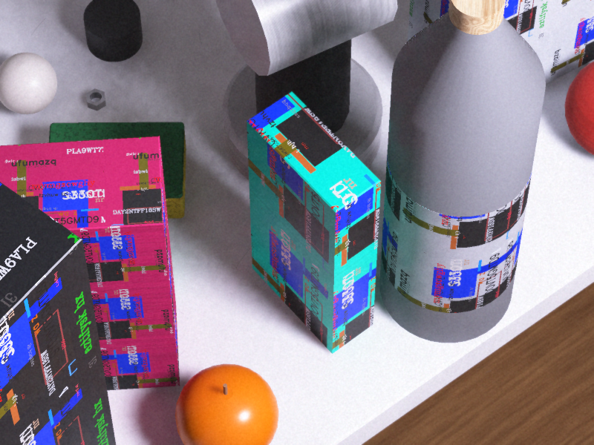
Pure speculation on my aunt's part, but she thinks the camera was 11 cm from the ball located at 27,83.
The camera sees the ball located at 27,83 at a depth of 149 cm.
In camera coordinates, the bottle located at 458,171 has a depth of 125 cm.
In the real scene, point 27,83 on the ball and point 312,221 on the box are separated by 28 cm, point to point.
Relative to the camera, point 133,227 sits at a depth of 124 cm.
